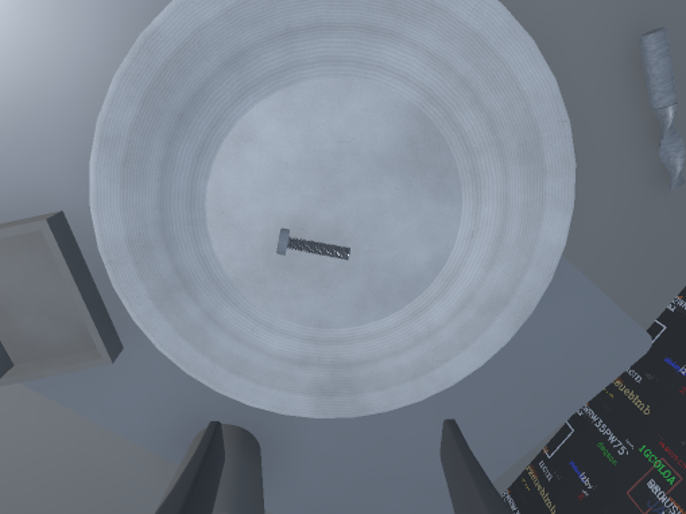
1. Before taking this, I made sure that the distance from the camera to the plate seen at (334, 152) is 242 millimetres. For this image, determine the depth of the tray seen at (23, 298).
257 millimetres
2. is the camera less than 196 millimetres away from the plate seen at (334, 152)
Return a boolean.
False
